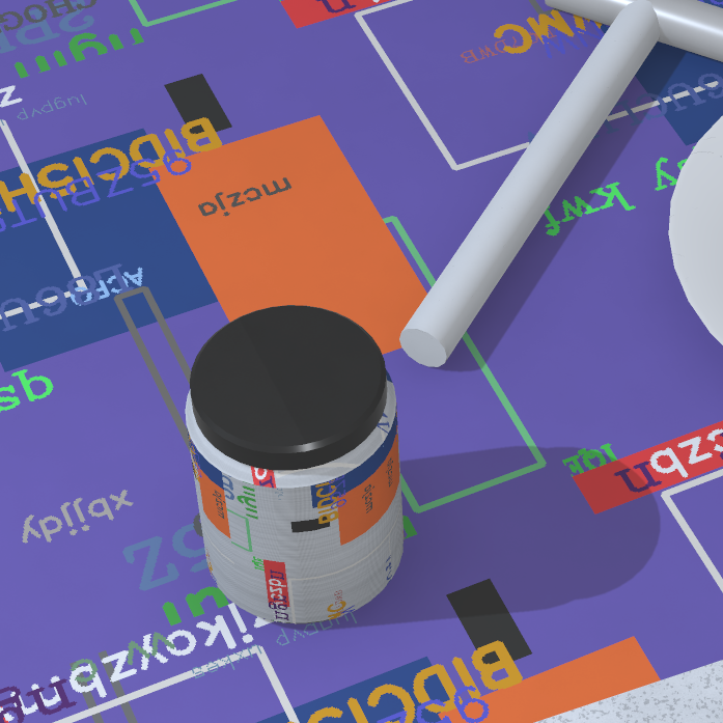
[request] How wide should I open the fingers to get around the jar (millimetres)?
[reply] Roughly 85 millimeters.
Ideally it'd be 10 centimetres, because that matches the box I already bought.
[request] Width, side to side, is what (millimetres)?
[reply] Approximately 85 millimeters.
